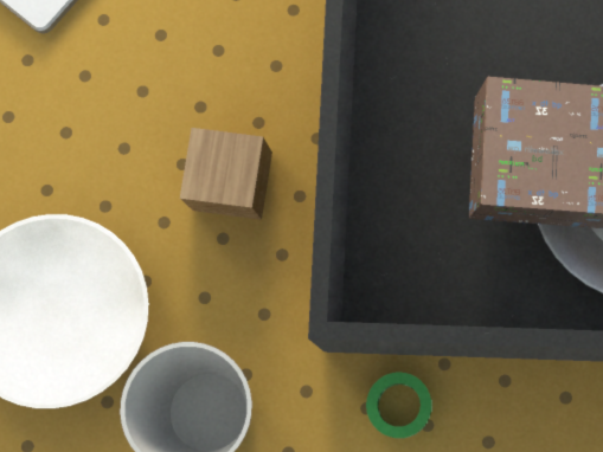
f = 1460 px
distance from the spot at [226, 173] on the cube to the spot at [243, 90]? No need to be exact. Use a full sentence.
From the spot at [226, 173] on the cube to the spot at [243, 90] it is 4 inches.

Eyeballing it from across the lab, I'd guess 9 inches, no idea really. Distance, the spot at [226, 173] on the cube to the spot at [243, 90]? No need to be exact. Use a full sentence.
In the real scene, the spot at [226, 173] on the cube and the spot at [243, 90] are separated by 4 inches, point to point.

